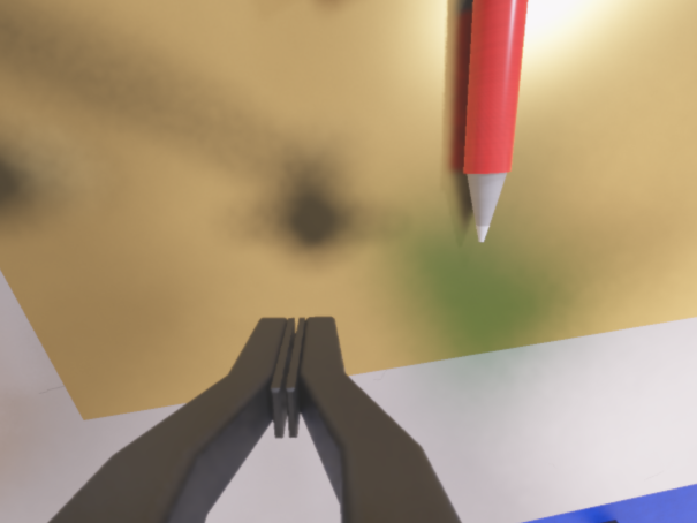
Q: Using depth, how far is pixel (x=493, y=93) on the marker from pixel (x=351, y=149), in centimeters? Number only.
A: 5.3
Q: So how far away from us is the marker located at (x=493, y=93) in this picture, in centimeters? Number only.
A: 10.9
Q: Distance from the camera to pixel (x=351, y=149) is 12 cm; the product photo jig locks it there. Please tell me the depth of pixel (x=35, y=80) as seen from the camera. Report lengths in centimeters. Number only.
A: 10.6
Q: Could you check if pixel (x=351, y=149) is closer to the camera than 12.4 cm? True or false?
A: true
